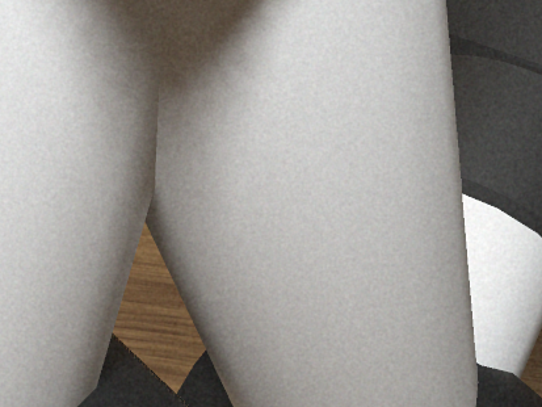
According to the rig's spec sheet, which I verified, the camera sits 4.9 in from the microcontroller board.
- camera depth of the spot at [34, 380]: 8.9 in
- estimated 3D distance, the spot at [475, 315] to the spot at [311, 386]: 3.9 in
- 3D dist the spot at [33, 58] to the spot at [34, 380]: 3.3 in
